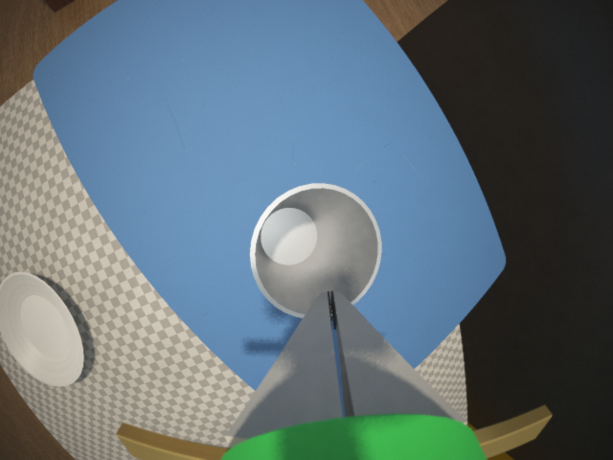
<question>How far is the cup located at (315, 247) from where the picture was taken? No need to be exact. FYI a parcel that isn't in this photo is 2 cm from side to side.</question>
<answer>28 cm</answer>
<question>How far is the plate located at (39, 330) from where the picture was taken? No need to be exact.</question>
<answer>21 cm</answer>
